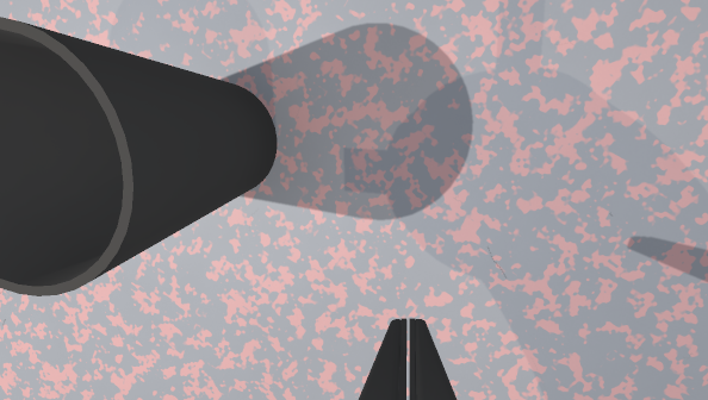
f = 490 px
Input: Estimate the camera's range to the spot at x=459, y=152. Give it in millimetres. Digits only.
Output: 213
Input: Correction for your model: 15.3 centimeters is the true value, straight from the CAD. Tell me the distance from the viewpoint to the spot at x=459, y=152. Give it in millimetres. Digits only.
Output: 153
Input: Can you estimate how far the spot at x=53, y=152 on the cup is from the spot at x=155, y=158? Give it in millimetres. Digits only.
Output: 53
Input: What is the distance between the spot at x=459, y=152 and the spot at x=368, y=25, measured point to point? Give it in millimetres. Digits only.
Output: 48
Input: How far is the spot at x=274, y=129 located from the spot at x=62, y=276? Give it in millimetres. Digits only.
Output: 79
